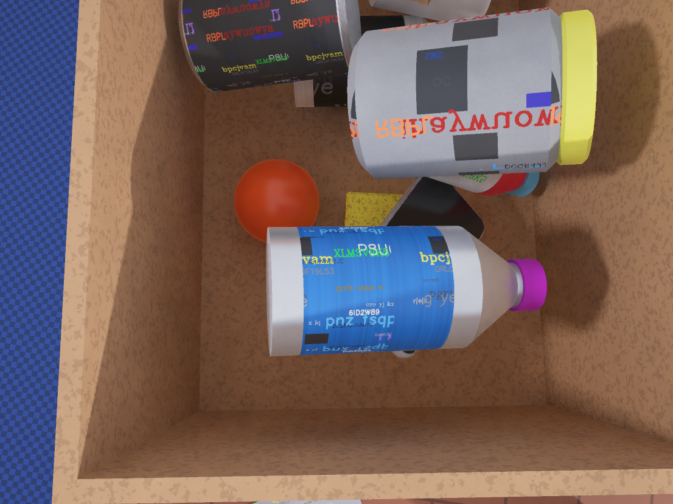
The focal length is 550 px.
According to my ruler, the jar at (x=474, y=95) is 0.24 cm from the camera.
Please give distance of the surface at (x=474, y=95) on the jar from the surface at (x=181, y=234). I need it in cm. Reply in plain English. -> That's roughly 22.7 cm.
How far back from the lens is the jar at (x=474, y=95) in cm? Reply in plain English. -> 0.24 cm can't be right. It looks like about 27.1 cm.
